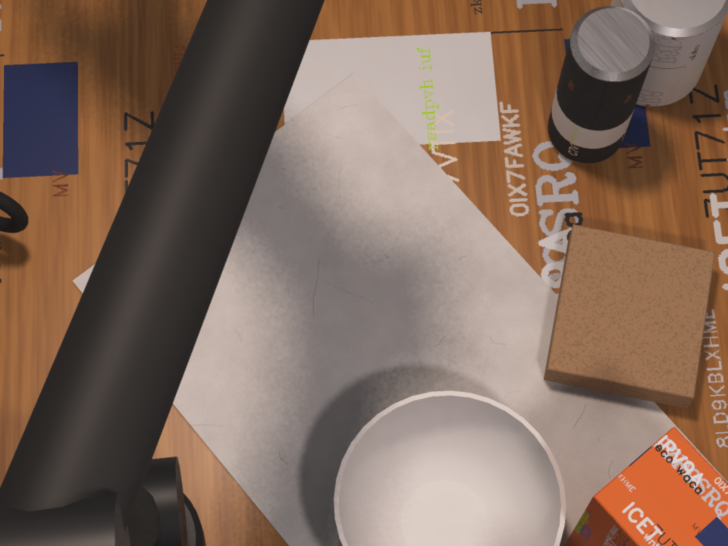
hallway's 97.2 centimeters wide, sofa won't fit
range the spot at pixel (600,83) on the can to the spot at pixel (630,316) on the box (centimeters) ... 15.7
